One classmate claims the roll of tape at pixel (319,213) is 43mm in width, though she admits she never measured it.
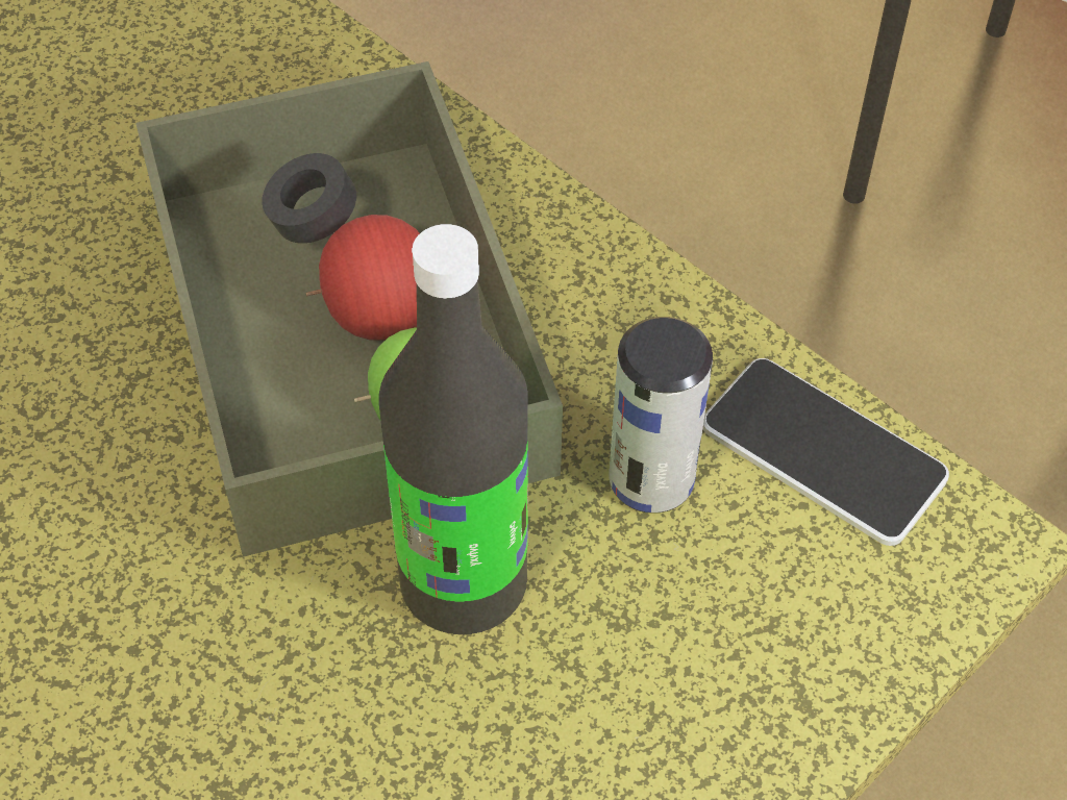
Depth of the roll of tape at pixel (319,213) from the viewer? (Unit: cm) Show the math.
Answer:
True size: about 5.6 cm
Endpoints: (272, 222), (346, 173)
Size in pixels = sqrt((346 - 272)^2 + (222 - 173)^2) = 89 px
Focal length: about 1750 px
Distance = focal length * true size / size in pixels = 1750 * 5.6 / 89 = 110.1 cm
